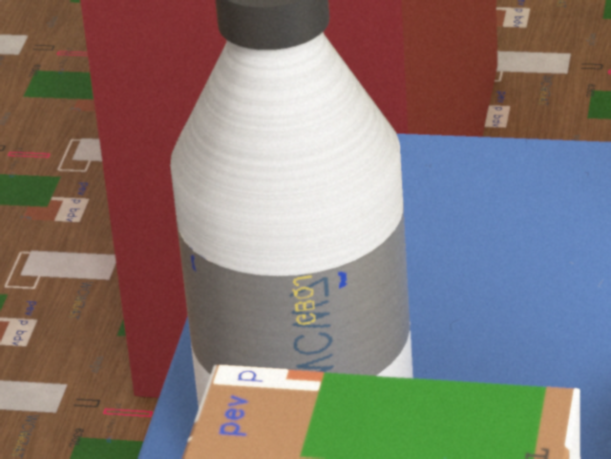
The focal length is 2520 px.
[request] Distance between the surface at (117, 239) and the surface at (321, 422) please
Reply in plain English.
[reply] Straight-line distance, the surface at (117, 239) to the surface at (321, 422): 153 cm.
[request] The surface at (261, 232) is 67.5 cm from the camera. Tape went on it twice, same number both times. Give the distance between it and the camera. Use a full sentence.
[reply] Along the camera's viewing axis, the surface at (261, 232) is 67.5 cm out.
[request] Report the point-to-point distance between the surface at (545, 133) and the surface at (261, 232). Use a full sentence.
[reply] A string stretched from the surface at (545, 133) to the surface at (261, 232) would measure 172.7 cm.
